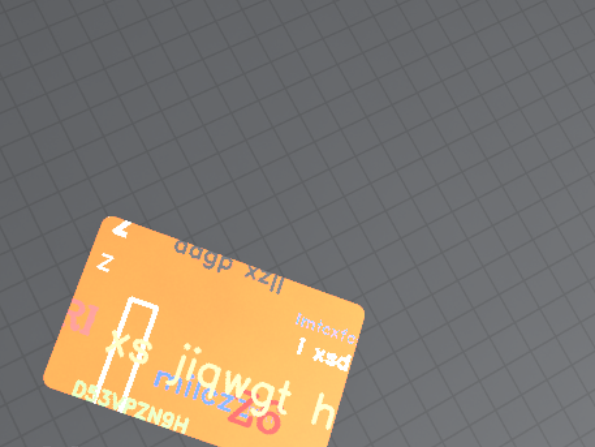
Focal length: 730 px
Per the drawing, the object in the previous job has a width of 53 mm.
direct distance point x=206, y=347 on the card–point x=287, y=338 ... 25 mm.
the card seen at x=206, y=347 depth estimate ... 215 mm.
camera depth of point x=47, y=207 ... 212 mm.
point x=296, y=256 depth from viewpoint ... 229 mm.
